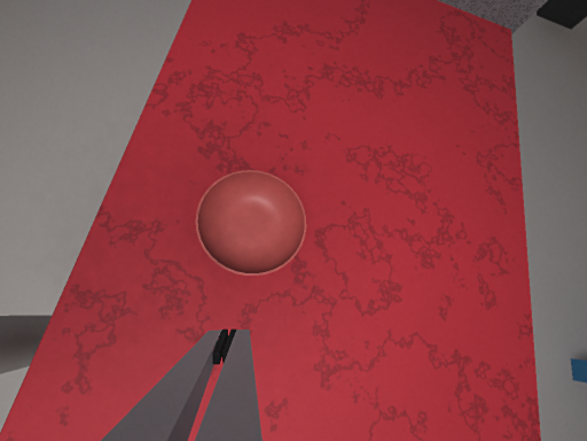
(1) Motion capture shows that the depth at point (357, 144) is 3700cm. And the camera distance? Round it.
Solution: Roughly 53cm. The 3700cm figure must have the wrong number or unit.
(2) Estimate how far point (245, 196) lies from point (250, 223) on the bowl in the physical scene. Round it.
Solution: Roughly 4cm.
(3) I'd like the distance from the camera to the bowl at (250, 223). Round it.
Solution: Roughly 44cm.
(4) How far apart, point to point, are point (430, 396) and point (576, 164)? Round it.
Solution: Roughly 221cm.
